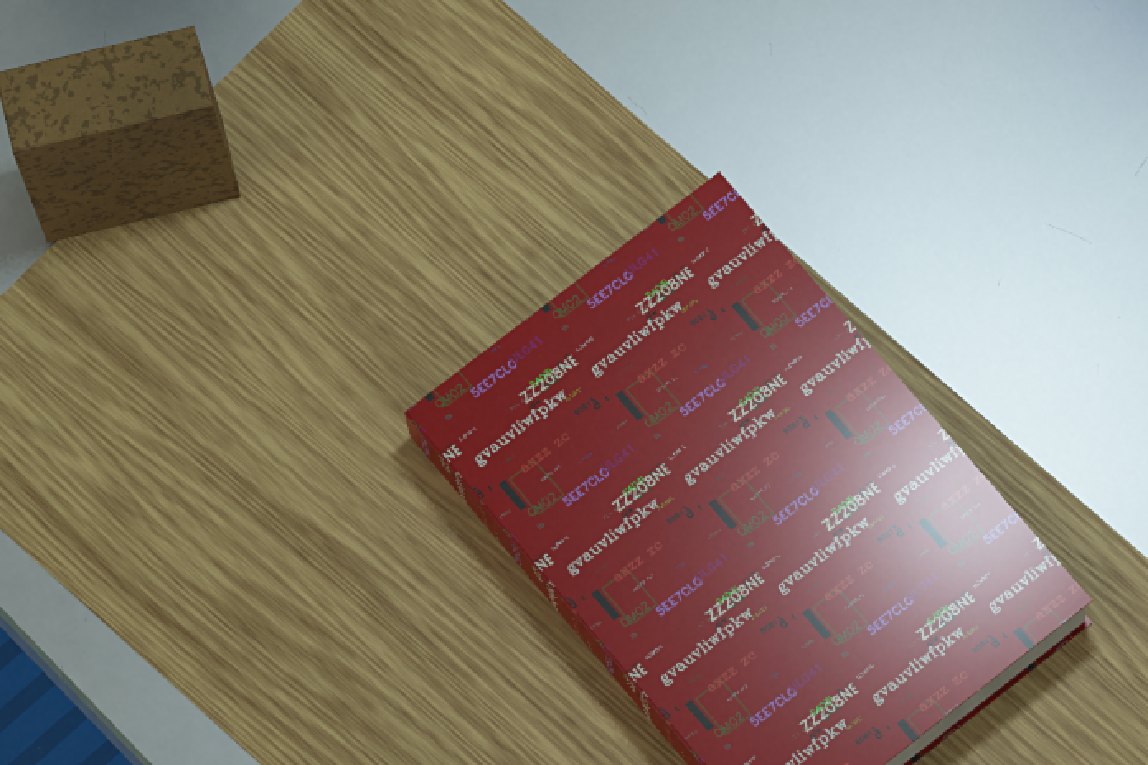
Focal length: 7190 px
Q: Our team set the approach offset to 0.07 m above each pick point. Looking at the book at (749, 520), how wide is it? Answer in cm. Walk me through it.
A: Depth ≈ 253.8 cm
Endpoints: (591, 650), (904, 385)
Size in the image = √((904 − 591)² + (650 − 385)²) = 410 px
True size = depth × size in the image / focal length = 253.8 × 410 / 7190 = 14.5 cm
